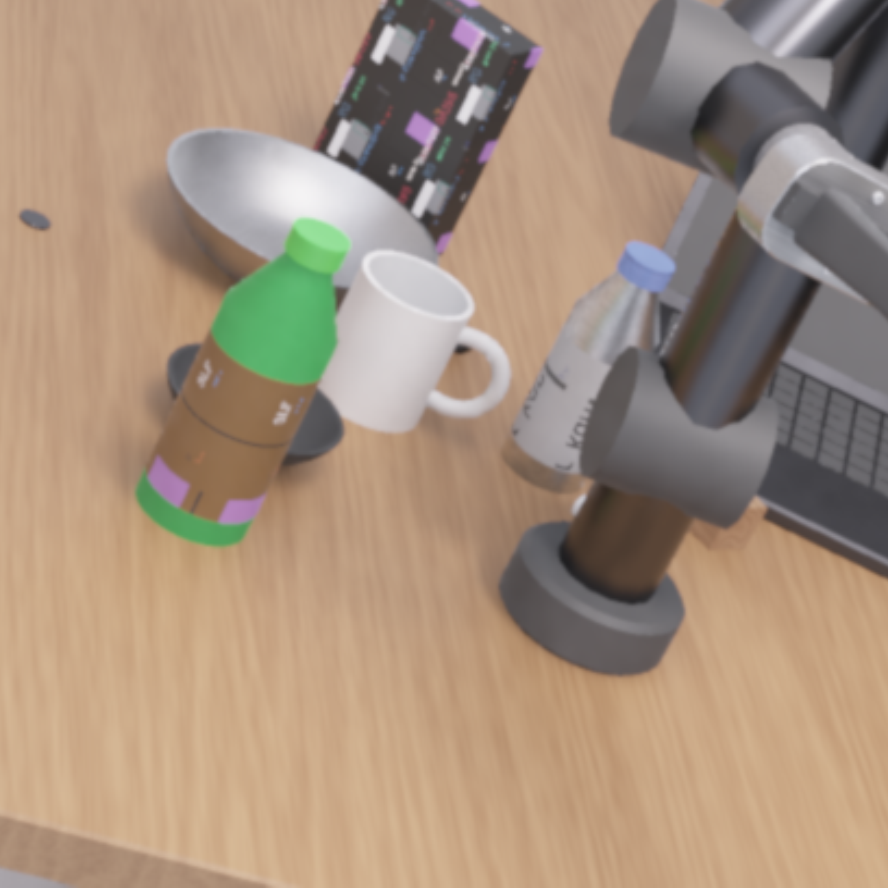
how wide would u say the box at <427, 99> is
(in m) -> 0.1 meters
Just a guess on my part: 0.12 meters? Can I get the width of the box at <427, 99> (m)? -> 0.1 meters
